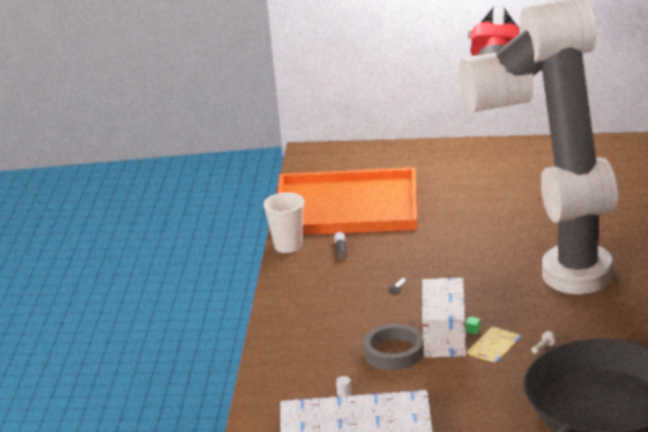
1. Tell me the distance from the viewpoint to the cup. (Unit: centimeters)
about 276cm
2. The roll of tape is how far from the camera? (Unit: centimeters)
about 246cm
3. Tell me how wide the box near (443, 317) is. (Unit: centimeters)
about 6cm
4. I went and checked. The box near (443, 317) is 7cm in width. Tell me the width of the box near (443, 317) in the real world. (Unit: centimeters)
7cm
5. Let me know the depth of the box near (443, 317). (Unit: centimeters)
about 269cm
